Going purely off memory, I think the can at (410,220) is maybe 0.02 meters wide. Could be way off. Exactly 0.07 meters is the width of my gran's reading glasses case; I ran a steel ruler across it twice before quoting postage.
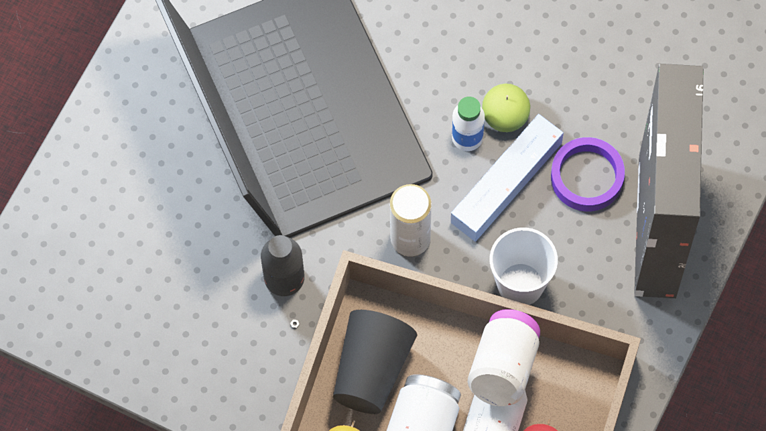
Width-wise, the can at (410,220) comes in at 0.05 meters.
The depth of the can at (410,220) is 3.37 meters.
